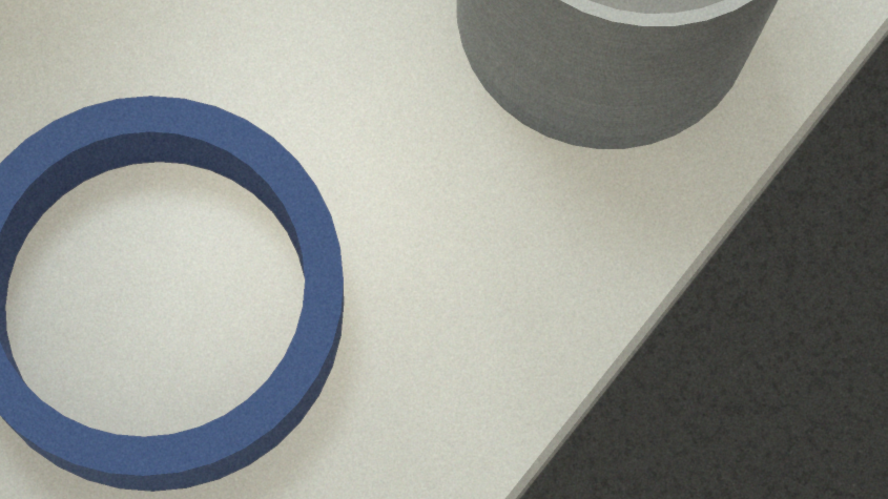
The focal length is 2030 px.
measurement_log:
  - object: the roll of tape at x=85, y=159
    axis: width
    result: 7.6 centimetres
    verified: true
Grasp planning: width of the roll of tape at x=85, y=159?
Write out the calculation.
True span = 7.6 cm (from the question)
Answer: 7.6 cm
